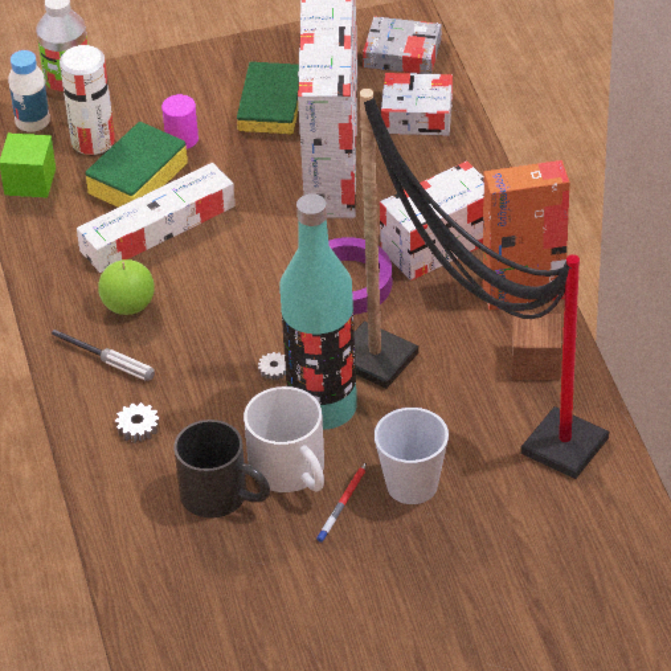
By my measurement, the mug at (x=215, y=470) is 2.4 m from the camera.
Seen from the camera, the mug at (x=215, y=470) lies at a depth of 2.4 m.
